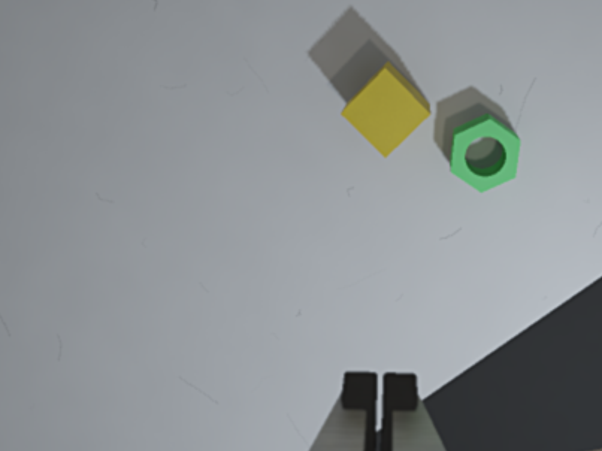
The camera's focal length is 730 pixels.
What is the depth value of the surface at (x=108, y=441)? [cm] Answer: 45.7
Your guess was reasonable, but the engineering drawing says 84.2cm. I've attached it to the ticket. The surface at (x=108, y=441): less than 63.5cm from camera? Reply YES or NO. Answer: NO
